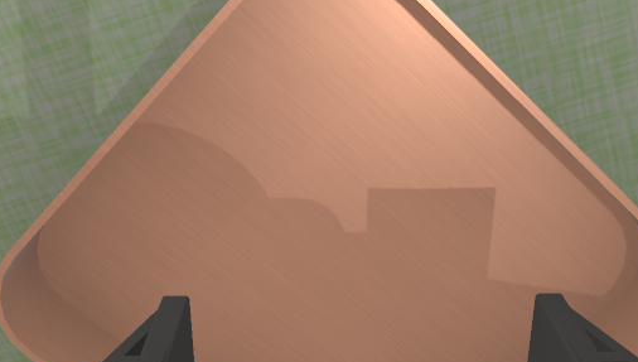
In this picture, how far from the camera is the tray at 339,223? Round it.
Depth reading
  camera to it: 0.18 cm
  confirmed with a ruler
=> I think there's been a mix-up: it looks like 0.18 m, not 0.18 cm.
